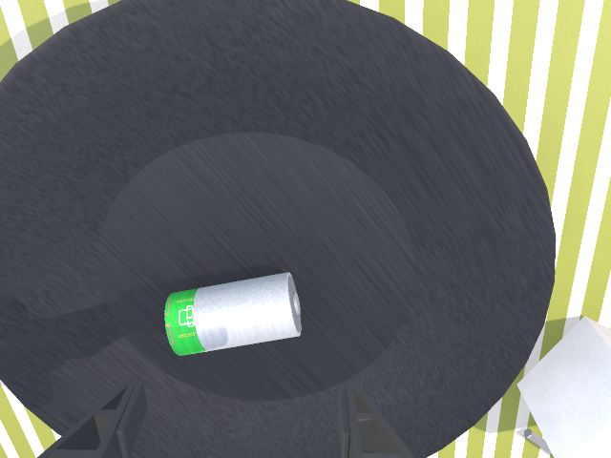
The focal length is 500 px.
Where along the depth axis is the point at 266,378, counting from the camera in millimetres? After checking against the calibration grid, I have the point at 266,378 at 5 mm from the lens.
Roughly 240 mm. The 5 mm figure must have the wrong number or unit.
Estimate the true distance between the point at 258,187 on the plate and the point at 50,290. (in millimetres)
approximately 98 mm
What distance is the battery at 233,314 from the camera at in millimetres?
approximately 193 mm
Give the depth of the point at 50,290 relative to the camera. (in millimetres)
approximately 209 mm
